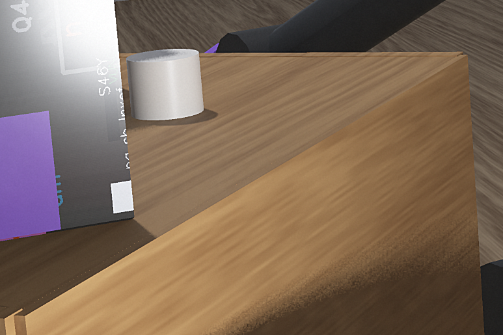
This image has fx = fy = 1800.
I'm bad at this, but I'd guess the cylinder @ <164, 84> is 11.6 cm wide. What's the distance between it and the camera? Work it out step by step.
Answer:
Physical size ≈ 2.9 cm
Endpoints: (129, 87), (201, 81)
Size in the image = √((201 − 129)² + (87 − 81)²) = 72 px
Depth = focal length × physical size / size in the image = 1800 × 2.9 / 72 = 72.5 cm
